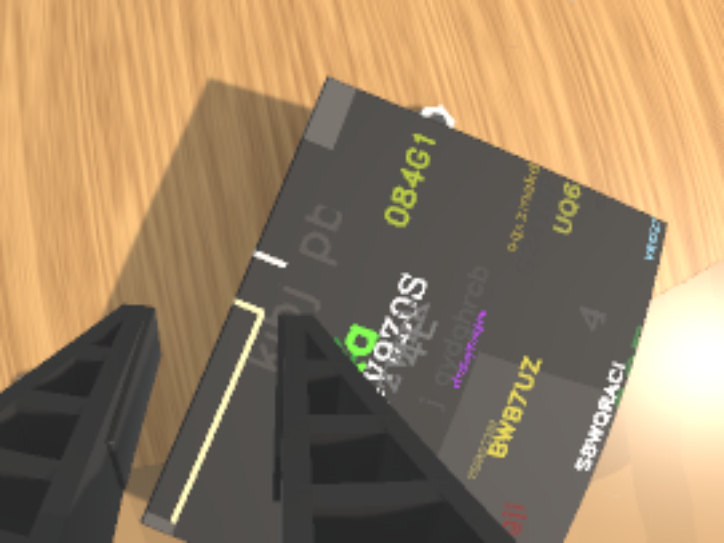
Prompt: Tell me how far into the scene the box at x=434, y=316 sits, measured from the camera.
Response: 16.4 cm

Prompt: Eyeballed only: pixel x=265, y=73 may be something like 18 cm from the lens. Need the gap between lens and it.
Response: 19.1 cm

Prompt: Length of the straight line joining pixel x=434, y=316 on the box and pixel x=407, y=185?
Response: 3.9 cm

